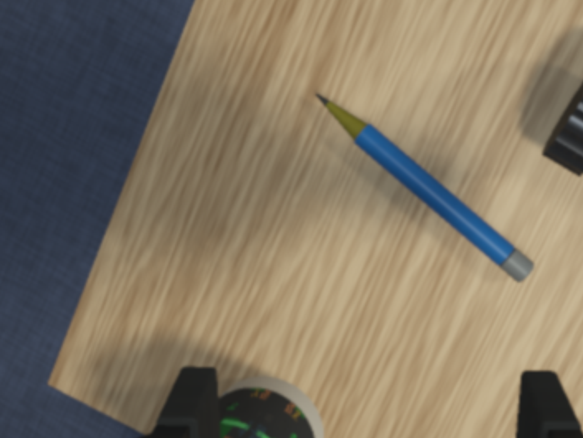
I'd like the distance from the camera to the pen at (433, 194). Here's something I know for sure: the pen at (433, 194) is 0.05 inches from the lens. That 0.05 inches doesn't fit this picture. I'd estimate 11.9 inches.
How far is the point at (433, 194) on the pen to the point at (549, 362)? Just about 3.5 inches.
